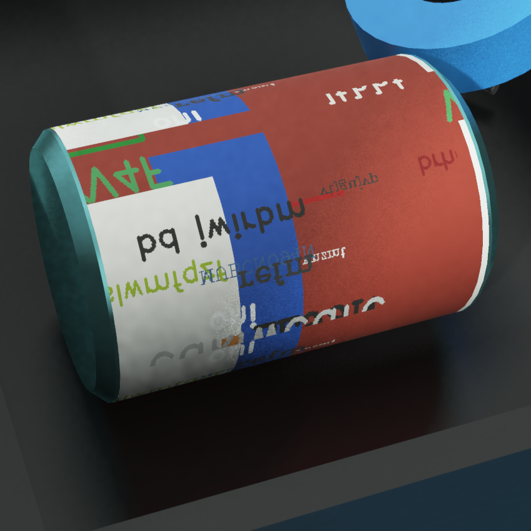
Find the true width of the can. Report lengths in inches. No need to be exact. Approximately 3 inches
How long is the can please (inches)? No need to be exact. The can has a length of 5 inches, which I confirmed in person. 5 inches
